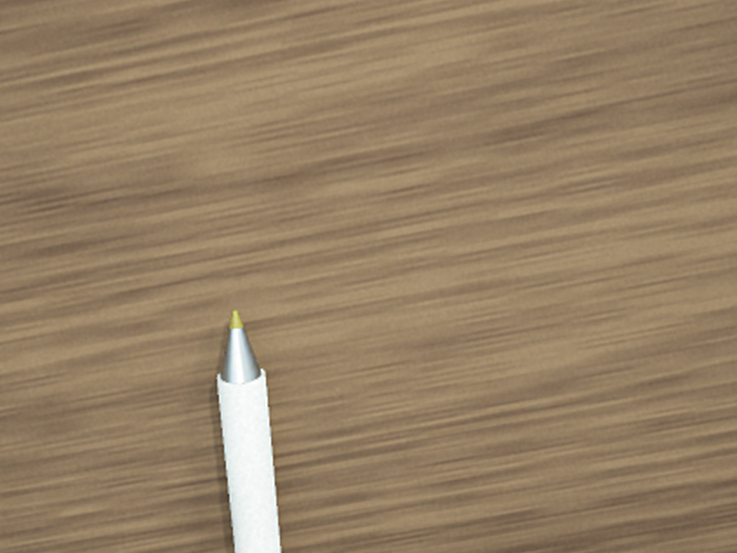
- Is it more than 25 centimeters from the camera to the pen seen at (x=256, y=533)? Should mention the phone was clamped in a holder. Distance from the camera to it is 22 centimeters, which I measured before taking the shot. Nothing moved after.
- No
